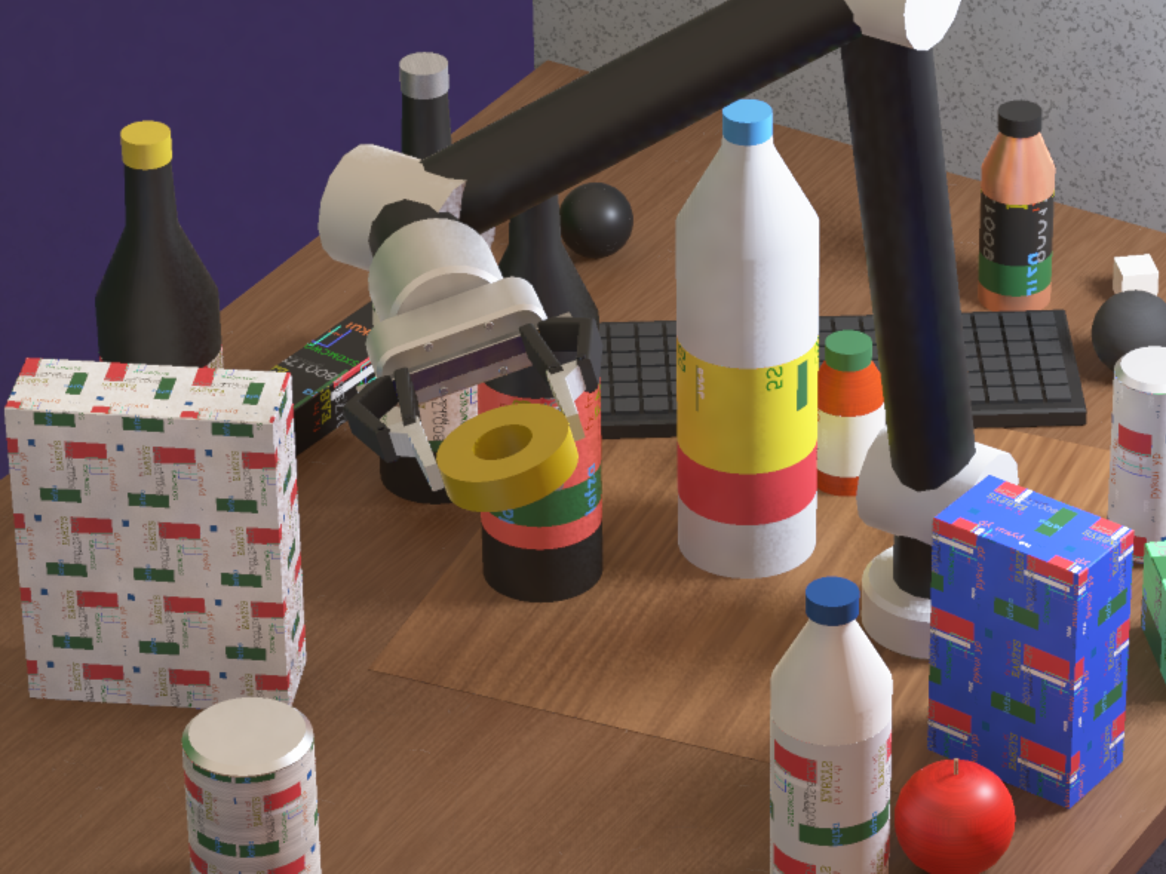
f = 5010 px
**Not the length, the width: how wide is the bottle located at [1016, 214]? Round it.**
~5 cm.

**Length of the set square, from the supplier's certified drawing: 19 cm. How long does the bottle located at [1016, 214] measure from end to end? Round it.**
~15 cm.

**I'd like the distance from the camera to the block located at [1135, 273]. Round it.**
~343 cm.

